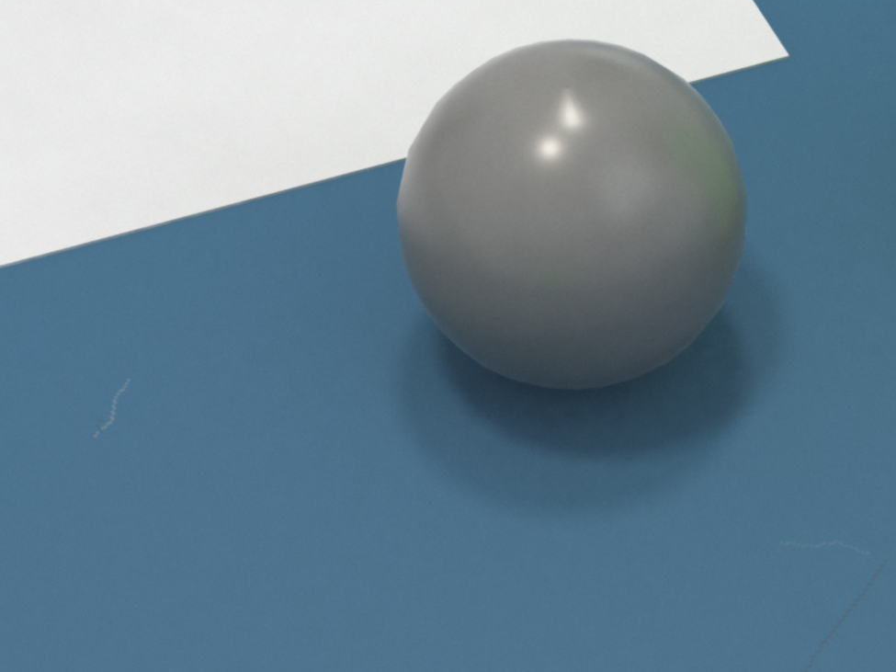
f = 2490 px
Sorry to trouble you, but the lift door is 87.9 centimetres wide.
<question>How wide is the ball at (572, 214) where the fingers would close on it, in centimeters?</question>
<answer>Probably around 5.5 centimetres.</answer>
